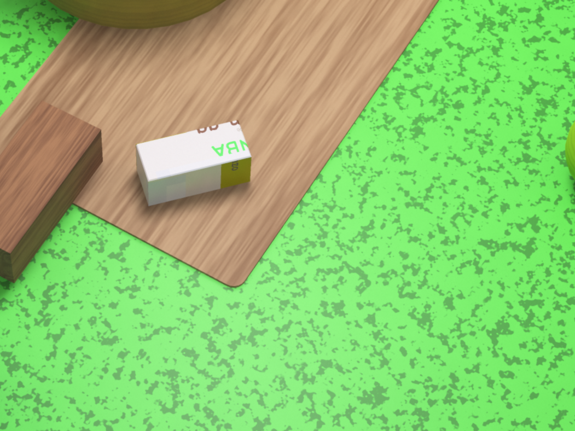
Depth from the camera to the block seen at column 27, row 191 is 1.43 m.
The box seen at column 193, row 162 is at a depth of 1.46 m.
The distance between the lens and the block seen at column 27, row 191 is 1.43 m.
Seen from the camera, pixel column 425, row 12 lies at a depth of 1.58 m.
